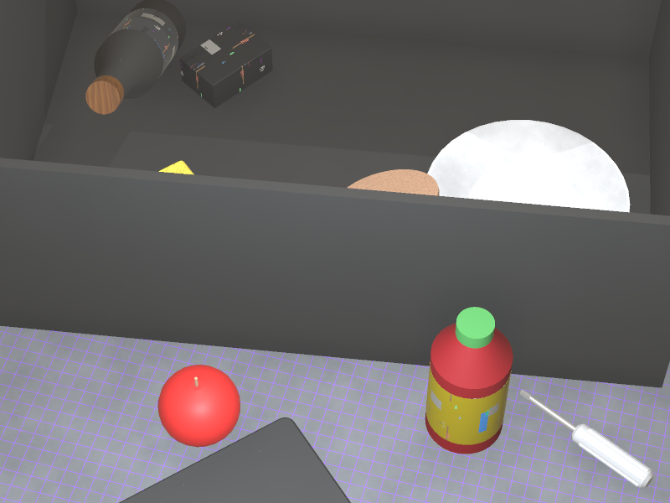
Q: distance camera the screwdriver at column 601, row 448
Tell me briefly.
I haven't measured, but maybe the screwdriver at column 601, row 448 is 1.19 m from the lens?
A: Maybe 1.32 m.
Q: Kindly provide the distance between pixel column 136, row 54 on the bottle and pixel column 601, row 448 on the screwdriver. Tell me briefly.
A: Around 0.54 m, point to point.
